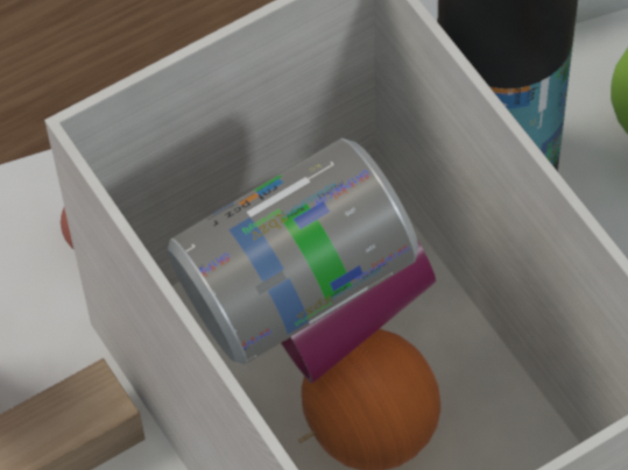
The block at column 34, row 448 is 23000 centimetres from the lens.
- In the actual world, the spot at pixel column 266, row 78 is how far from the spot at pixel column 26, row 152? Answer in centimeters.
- 96.9 centimetres.
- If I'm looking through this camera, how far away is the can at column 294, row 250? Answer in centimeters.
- 119.1 centimetres.
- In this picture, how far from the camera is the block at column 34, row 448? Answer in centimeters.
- That 23000 centimetres doesn't fit this picture. I'd estimate 133.1 centimetres.
